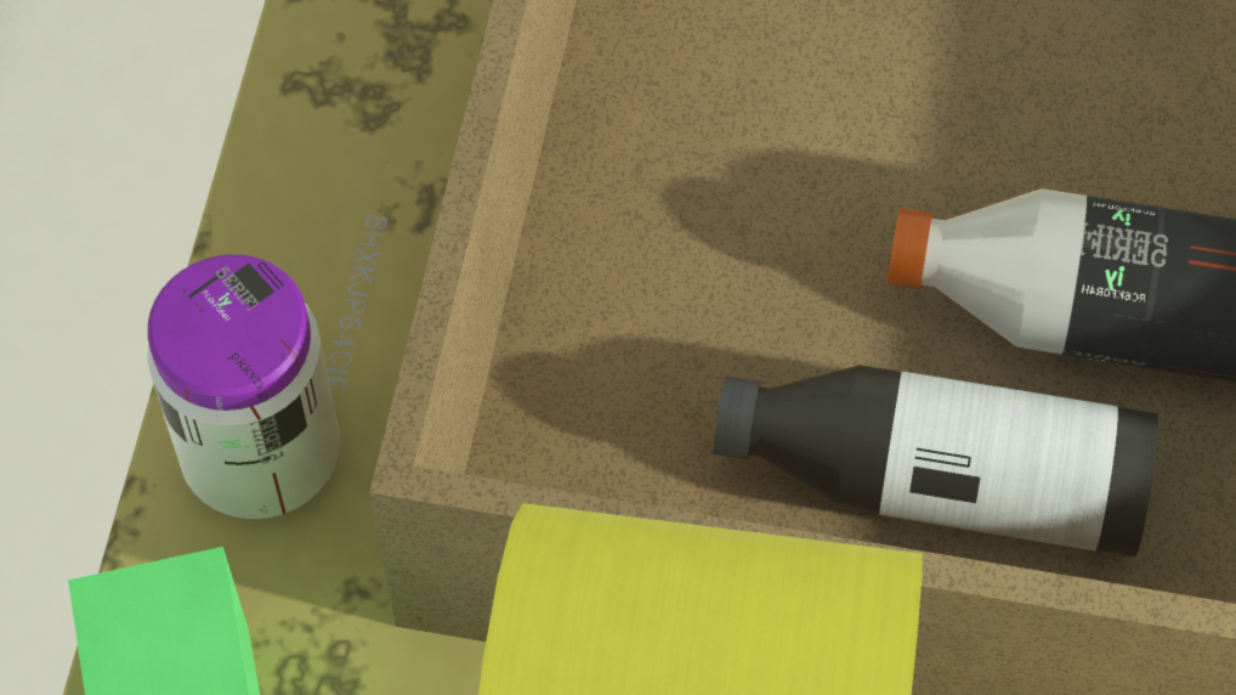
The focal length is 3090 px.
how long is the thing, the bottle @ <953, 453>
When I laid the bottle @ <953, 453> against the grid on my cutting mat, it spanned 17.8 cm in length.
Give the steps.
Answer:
Real size: about 17.8 cm (as stated)
No estimate is needed, so the answer is 17.8 cm.
